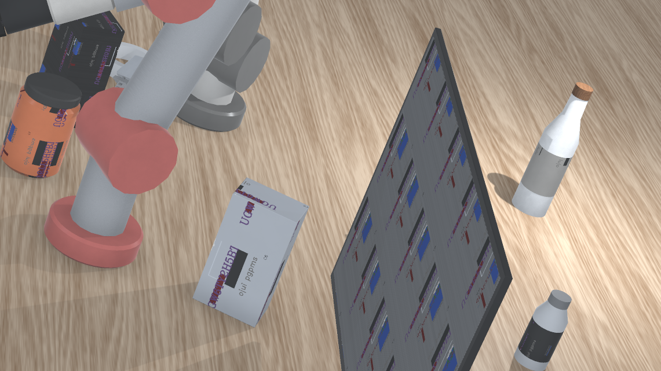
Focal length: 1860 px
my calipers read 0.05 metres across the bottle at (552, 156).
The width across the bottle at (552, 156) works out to 0.05 metres.
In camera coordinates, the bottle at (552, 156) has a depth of 2.53 metres.
